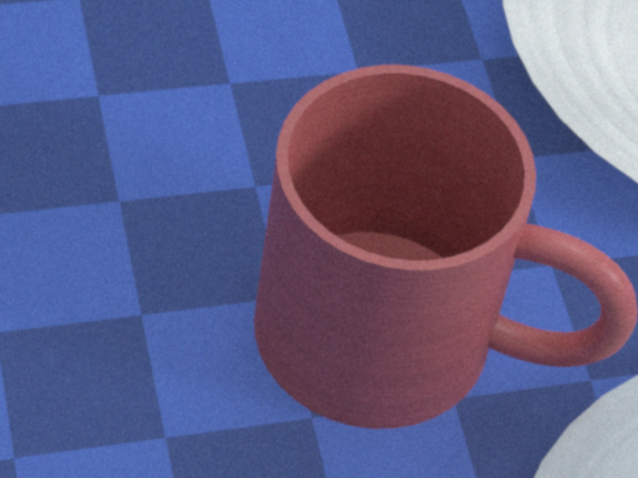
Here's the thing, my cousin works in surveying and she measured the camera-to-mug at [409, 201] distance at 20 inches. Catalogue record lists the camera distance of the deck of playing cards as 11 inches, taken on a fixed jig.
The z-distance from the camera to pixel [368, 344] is 18 inches.
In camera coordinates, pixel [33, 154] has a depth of 21 inches.
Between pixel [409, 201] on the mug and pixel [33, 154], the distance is 4 inches.
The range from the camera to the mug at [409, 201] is 20 inches.
